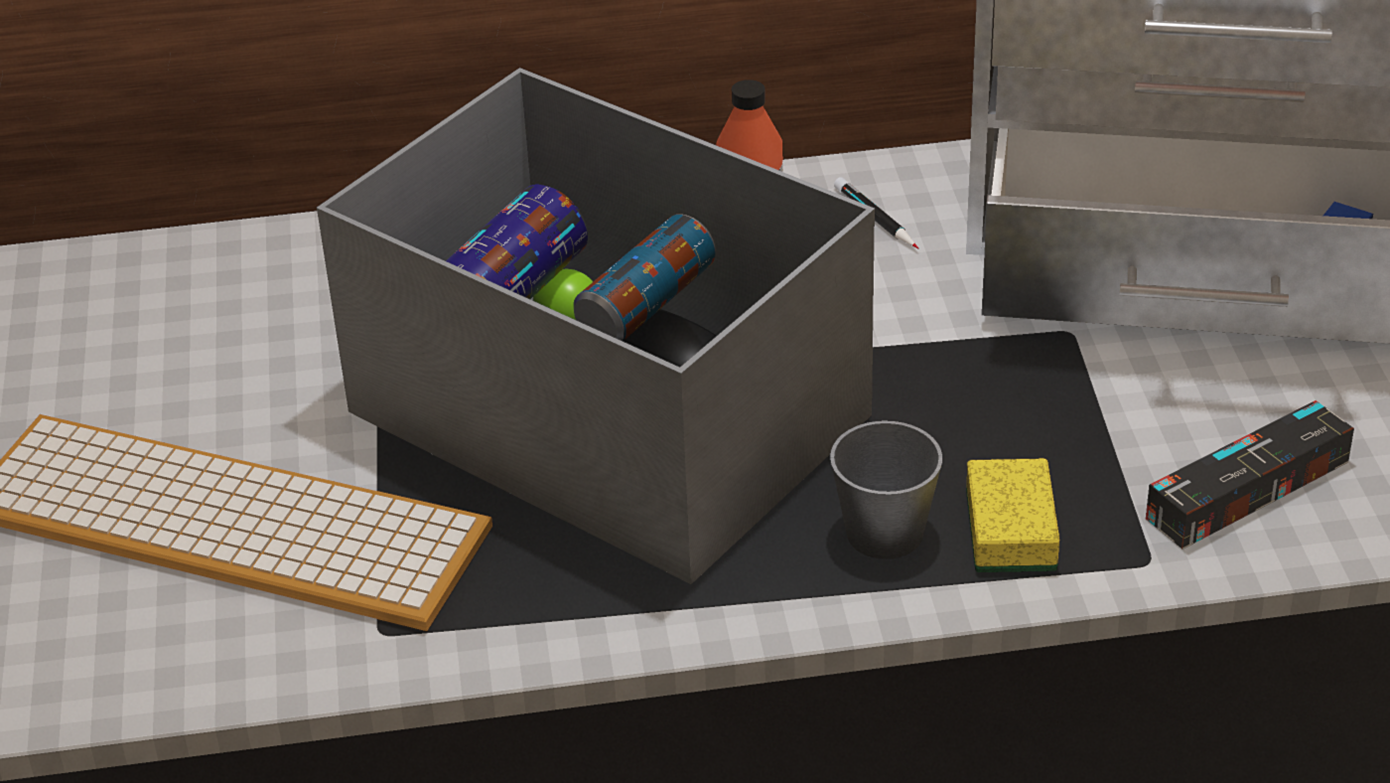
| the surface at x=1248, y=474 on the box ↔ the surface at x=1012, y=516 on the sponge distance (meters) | 0.2 |
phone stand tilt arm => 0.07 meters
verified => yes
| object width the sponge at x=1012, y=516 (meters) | 0.07 |
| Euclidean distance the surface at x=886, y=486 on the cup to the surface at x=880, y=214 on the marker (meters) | 0.41 |
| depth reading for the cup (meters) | 2.1 |
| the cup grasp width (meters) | 0.08 |
